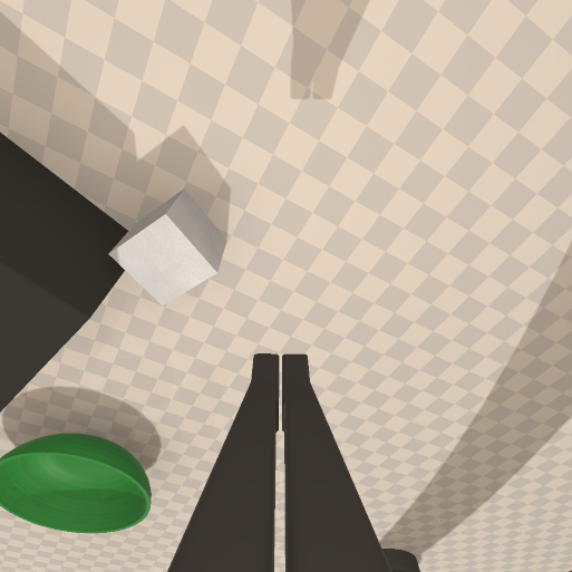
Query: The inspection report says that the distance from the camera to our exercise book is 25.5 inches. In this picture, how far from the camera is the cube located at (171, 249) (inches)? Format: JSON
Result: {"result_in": 6.2}
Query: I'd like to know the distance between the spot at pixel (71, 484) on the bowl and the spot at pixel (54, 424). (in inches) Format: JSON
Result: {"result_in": 3}
